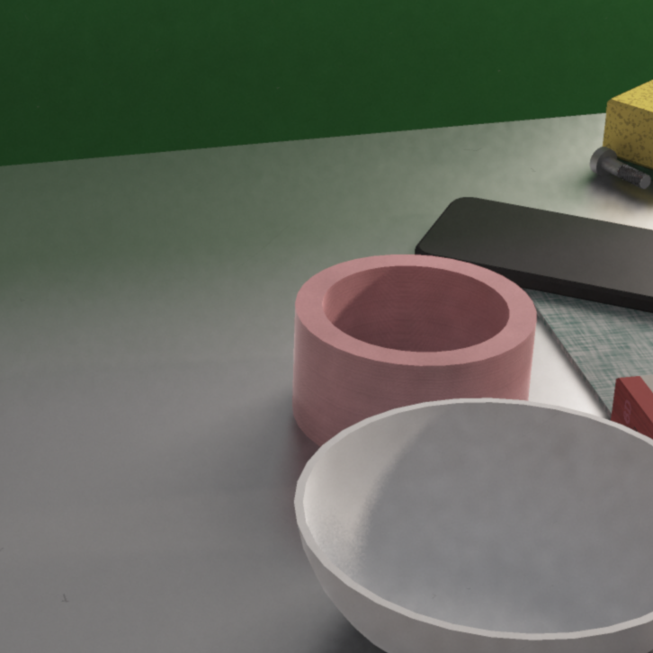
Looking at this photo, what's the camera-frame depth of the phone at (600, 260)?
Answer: The distance from the camera to the phone at (600, 260) is 0.859 meters.
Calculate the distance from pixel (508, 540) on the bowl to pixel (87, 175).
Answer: From pixel (508, 540) on the bowl to pixel (87, 175) it is 0.389 meters.
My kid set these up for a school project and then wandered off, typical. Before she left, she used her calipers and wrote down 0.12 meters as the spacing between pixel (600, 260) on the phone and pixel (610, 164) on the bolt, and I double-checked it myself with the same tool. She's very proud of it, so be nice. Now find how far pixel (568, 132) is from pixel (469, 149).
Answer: The direct distance between pixel (469, 149) and pixel (568, 132) works out to 0.064 meters.
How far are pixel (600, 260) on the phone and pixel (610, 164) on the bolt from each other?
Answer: The straight-line distance between pixel (600, 260) on the phone and pixel (610, 164) on the bolt is 0.12 meters.
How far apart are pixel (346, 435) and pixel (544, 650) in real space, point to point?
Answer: In the real scene, pixel (346, 435) and pixel (544, 650) are separated by 0.123 meters, point to point.
